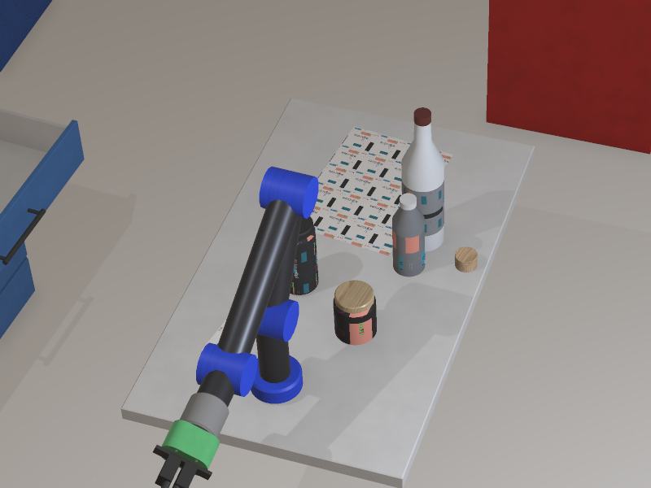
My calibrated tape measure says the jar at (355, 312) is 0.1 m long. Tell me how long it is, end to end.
0.1 m
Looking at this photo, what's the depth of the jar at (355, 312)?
2.9 m
